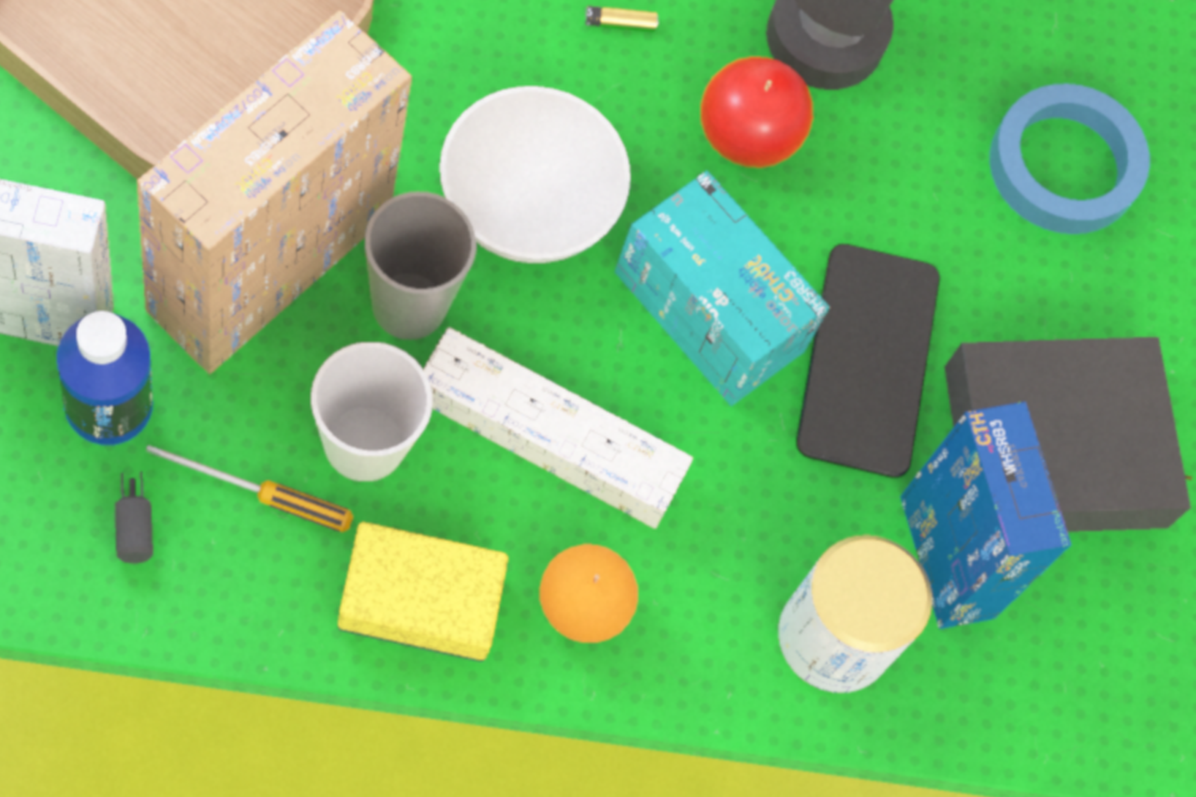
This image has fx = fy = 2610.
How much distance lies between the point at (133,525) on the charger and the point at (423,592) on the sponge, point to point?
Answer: About 0.19 meters
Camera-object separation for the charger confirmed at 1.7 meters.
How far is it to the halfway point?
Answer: 0.85 meters
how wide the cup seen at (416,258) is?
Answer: About 0.07 meters
